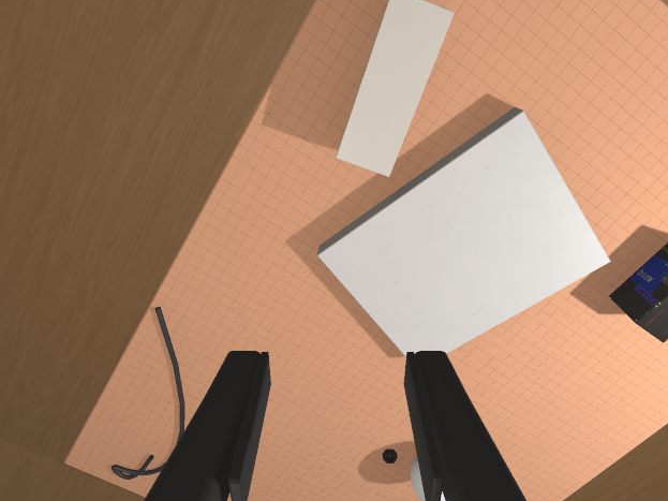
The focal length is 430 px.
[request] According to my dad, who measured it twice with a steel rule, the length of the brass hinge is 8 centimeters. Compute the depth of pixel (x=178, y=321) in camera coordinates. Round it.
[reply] 48 centimeters
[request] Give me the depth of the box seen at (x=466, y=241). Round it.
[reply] 39 centimeters
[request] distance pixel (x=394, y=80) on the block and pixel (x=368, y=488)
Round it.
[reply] 52 centimeters
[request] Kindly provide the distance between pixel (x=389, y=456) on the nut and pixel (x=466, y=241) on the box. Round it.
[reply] 32 centimeters
